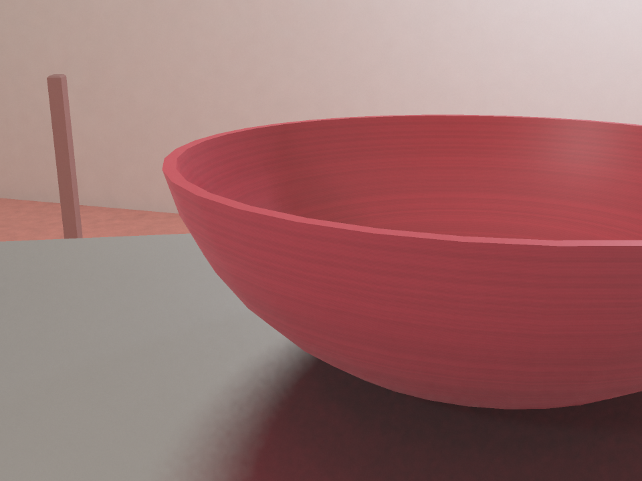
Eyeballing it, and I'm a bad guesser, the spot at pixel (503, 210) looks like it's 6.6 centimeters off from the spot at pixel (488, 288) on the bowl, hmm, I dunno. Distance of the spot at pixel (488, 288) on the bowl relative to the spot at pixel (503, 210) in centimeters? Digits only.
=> 14.2
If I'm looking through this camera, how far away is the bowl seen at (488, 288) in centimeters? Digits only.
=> 11.5
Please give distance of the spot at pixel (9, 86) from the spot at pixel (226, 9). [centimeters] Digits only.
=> 120.6
